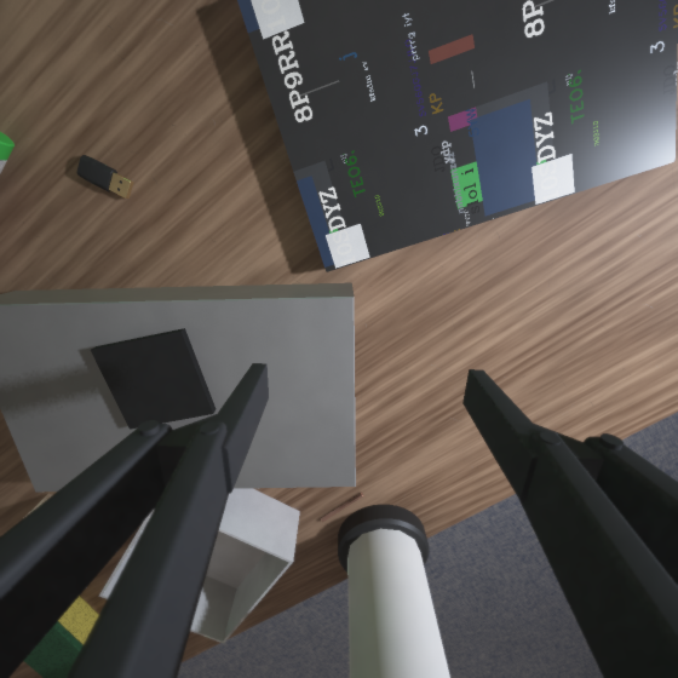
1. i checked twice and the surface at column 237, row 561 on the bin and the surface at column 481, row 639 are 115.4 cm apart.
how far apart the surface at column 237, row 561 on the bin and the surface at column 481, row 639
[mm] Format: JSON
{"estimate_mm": 1154}
